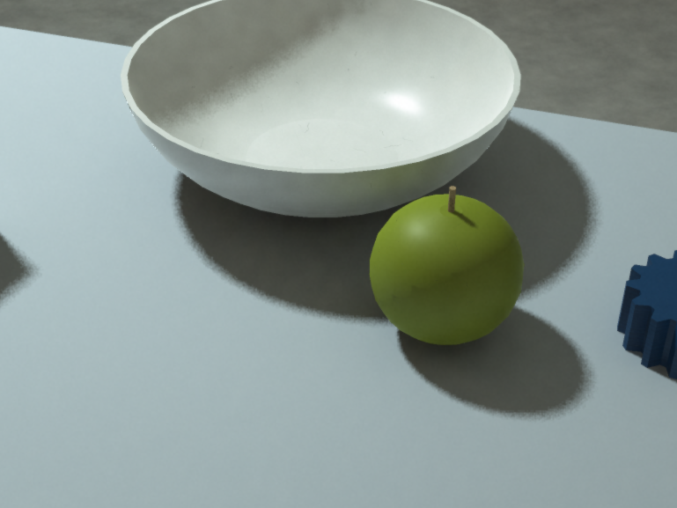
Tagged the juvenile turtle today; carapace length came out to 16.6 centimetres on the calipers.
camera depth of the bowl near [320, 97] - 61.3 centimetres.
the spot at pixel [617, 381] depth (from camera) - 44.9 centimetres.
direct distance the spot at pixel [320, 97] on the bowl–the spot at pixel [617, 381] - 24 centimetres.
